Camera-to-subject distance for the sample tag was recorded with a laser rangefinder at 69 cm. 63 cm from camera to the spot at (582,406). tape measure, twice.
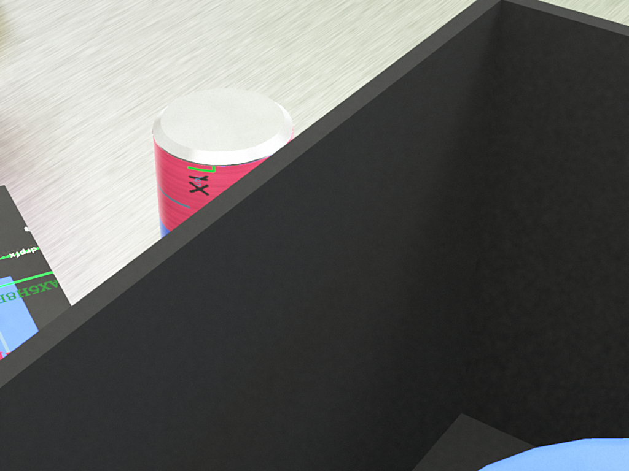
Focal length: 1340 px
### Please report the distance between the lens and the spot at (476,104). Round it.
56 cm.

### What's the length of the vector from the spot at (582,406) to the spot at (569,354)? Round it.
3 cm.

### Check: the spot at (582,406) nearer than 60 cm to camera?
No.

